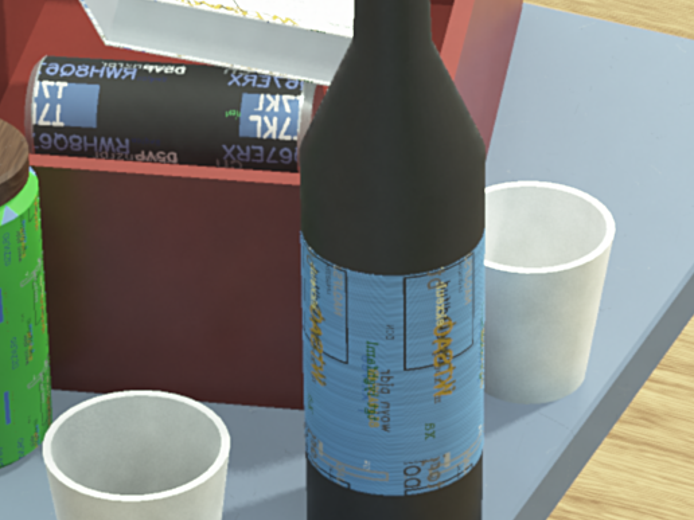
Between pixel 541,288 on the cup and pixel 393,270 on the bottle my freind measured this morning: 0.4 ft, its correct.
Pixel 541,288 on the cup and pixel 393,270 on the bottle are 0.4 ft apart.
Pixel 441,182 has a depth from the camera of 4 ft.
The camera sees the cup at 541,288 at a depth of 4.4 ft.
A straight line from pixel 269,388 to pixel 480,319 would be 0.4 ft long.
